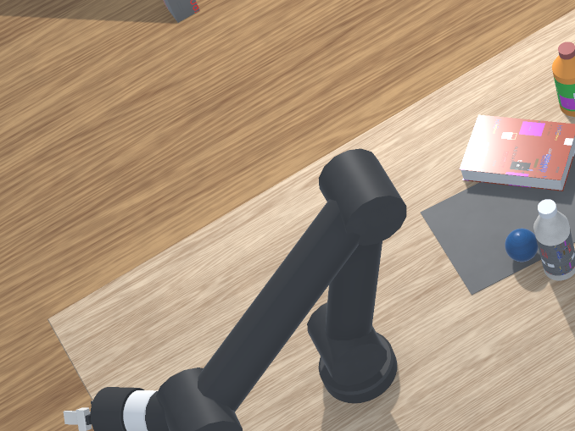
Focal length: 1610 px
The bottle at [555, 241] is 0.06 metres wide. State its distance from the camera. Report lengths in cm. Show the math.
Physical span = 6.0 cm, as given
Opposite edges: (537, 243), (571, 236)
Span in the image = √((571 - 537)² + (243 - 236)²) = 35 px
Depth = focal length × physical span / span in the image = 1610 × 6.0 / 35 = 276.0 cm
